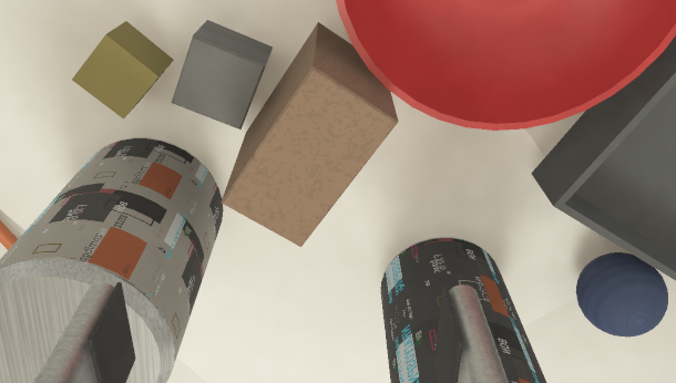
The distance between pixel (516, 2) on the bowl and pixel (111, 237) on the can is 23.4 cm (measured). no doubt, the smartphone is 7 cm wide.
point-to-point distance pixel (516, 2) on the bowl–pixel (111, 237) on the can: 23.4 cm
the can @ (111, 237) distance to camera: 25.4 cm
